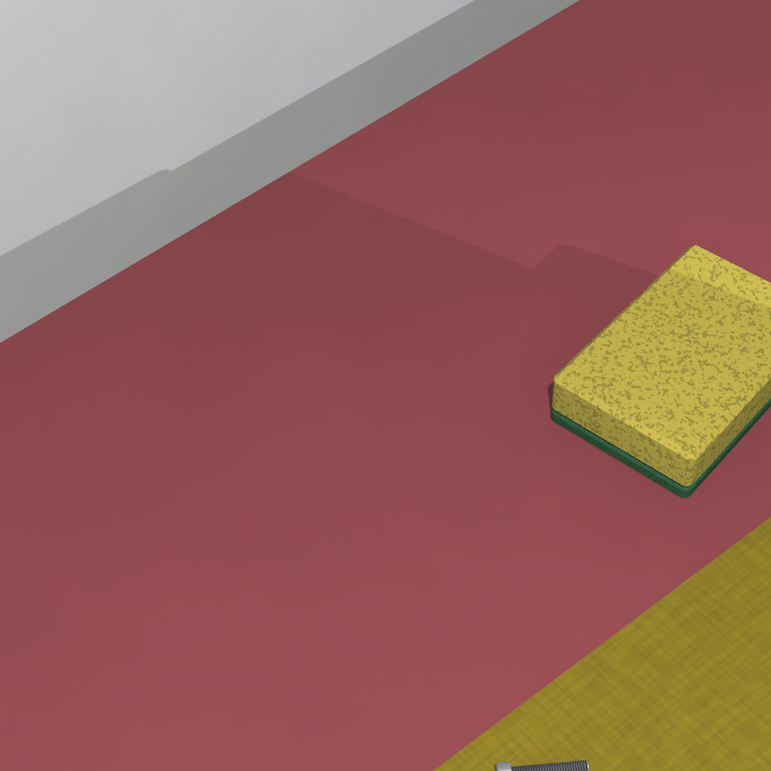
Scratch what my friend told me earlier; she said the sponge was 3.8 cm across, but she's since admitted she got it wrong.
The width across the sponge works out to 6.9 cm.
